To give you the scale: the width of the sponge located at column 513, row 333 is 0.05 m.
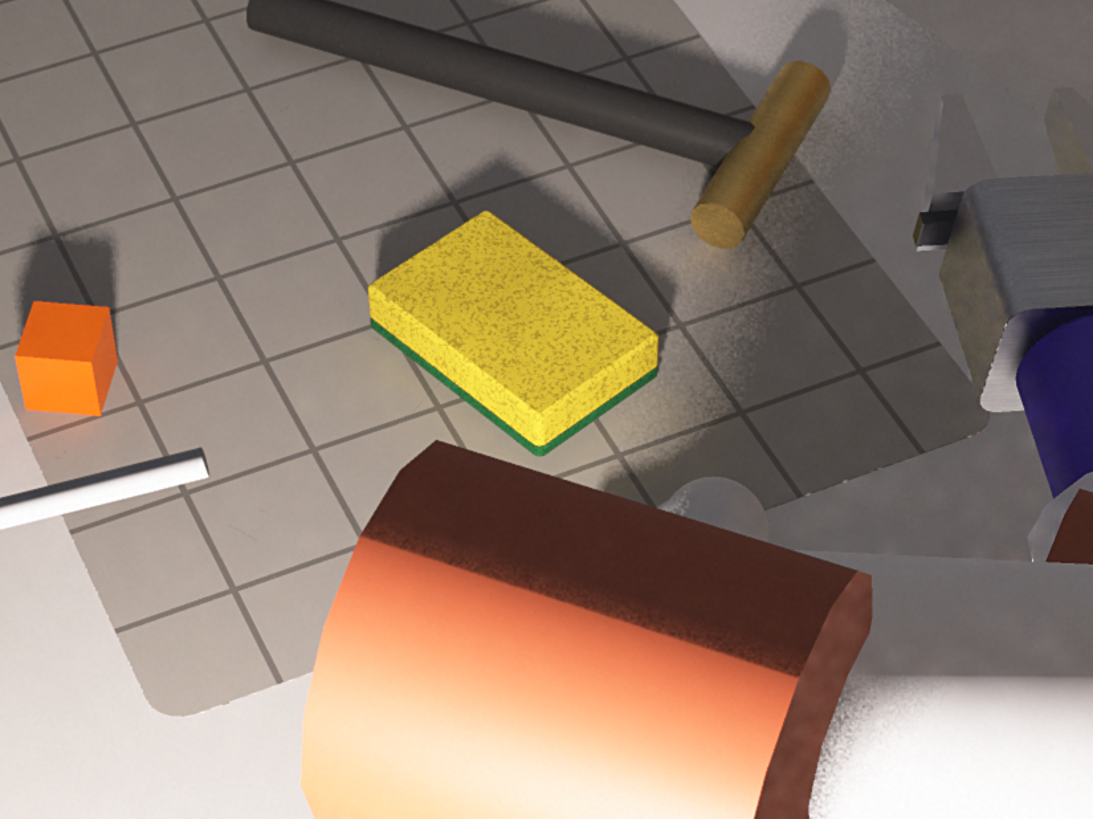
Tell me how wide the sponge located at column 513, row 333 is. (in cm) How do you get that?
True size = 5.0 cm (given)
No estimate is needed, so the answer is 5.0 cm.
